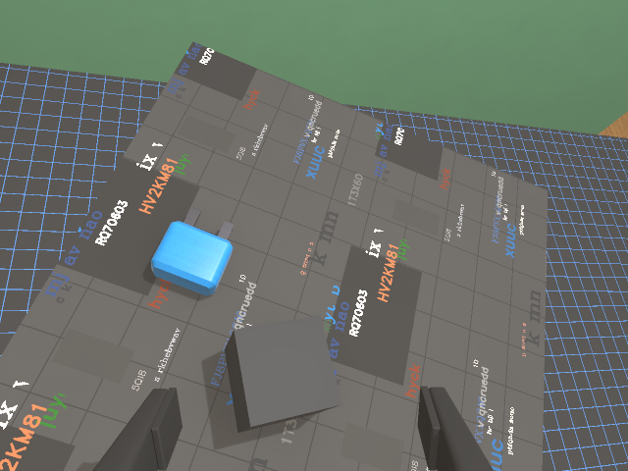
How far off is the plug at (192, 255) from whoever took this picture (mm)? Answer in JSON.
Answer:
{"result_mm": 269}
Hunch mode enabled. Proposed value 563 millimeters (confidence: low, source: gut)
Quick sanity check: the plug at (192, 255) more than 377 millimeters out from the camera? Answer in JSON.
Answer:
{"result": false}
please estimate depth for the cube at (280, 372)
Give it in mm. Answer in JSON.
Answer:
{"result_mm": 229}
